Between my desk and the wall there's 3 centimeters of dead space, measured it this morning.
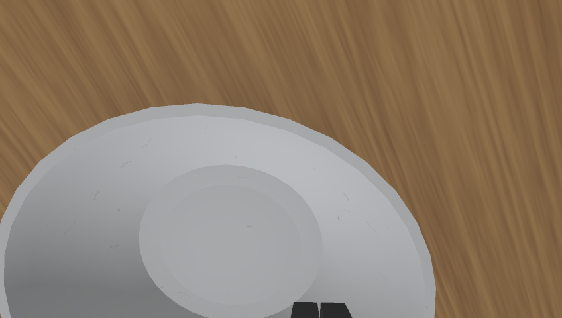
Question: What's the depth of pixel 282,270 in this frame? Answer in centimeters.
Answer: 16.1 centimeters

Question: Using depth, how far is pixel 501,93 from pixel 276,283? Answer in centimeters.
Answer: 10.8 centimeters

